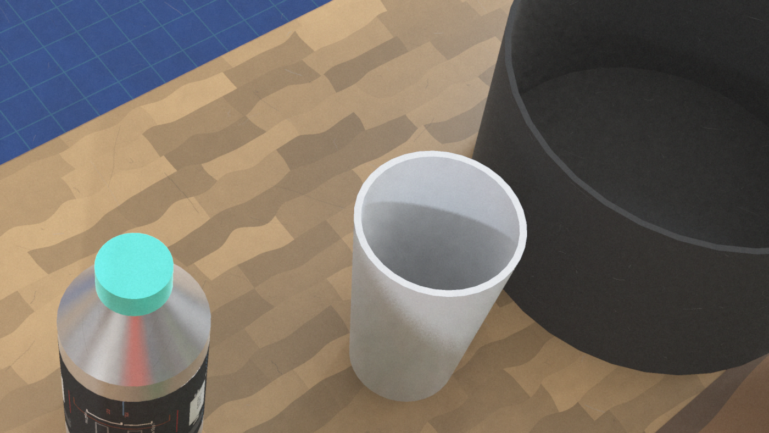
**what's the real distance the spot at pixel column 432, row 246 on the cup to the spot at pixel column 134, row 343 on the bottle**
My estimate is 16.6 cm.

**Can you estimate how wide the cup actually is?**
About 6.9 cm across.

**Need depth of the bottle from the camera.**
It's about 59.9 cm away.

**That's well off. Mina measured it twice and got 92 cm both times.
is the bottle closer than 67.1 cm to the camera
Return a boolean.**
False

